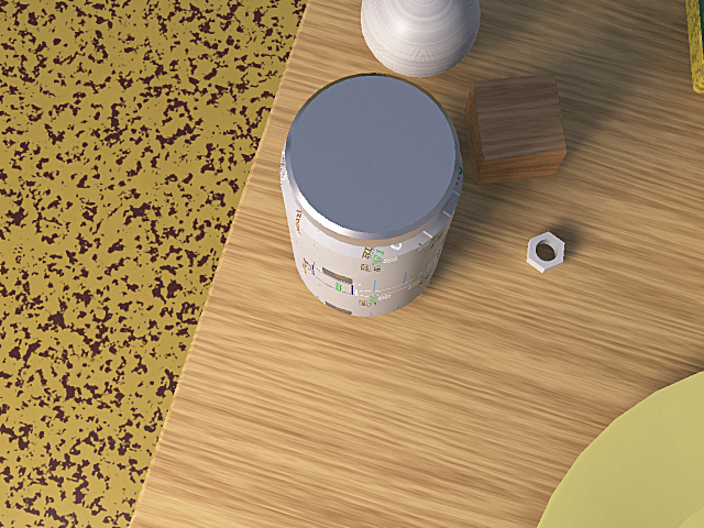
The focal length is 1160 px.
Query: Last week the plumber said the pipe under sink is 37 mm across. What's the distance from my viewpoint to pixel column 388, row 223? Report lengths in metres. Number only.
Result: 0.414
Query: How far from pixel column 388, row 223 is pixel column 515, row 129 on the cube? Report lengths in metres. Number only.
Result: 0.14
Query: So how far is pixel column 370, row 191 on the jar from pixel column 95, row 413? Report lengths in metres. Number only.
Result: 1.101
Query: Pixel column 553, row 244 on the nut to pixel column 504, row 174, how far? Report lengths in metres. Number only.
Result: 0.041
